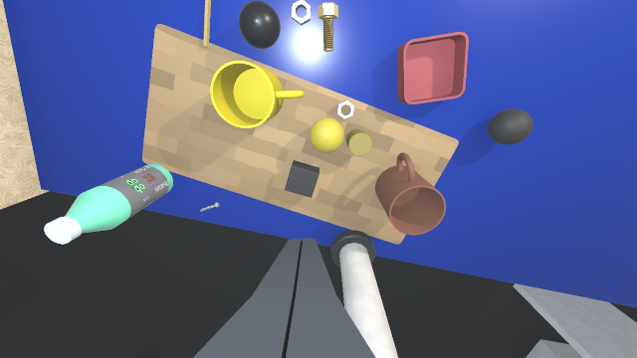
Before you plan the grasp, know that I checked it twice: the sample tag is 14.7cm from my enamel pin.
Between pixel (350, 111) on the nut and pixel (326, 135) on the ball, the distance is 6.6cm.
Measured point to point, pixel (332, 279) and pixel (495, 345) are 136.4cm apart.
